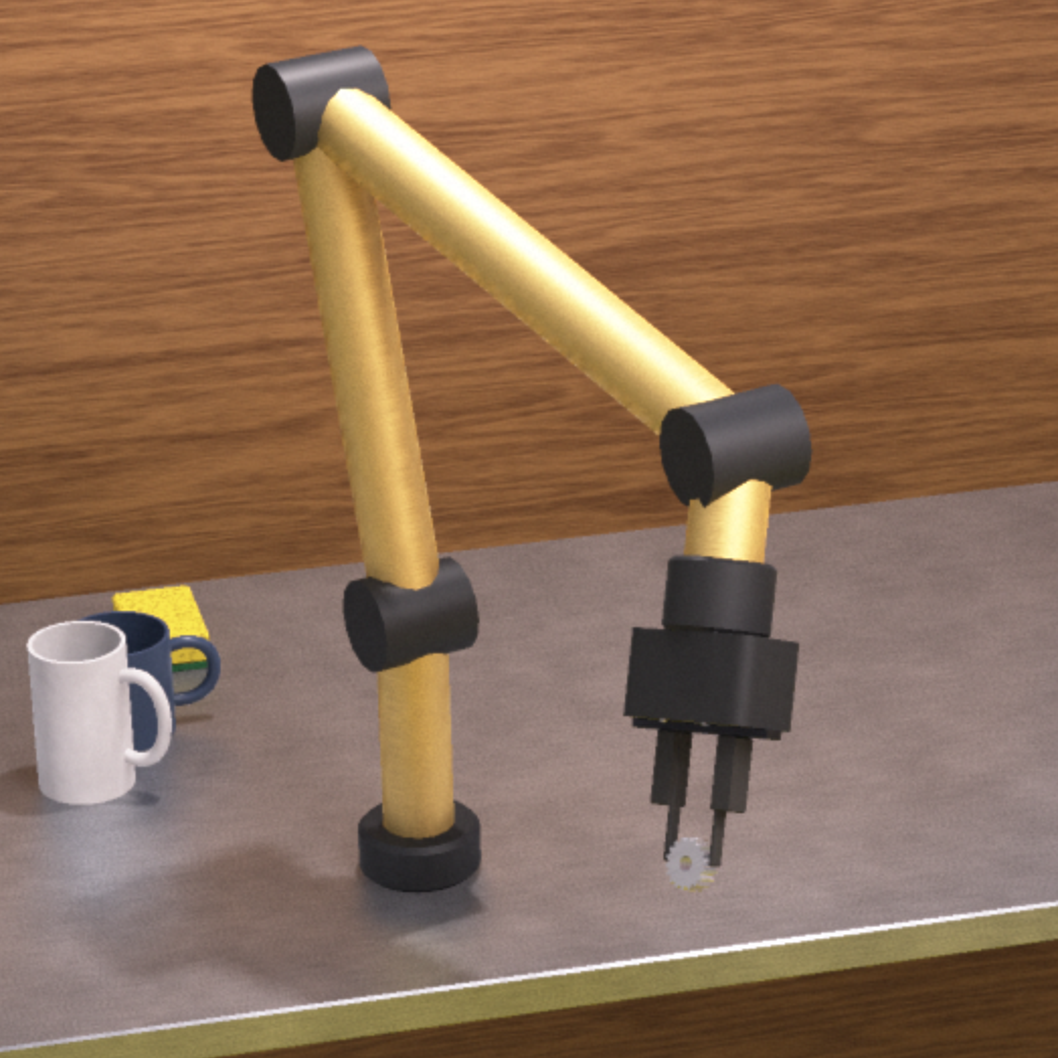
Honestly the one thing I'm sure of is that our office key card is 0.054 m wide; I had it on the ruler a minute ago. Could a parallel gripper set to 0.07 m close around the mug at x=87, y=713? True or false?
False
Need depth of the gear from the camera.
That's 2.59 m.
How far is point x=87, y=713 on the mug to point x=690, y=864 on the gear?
Roughly 0.59 m.
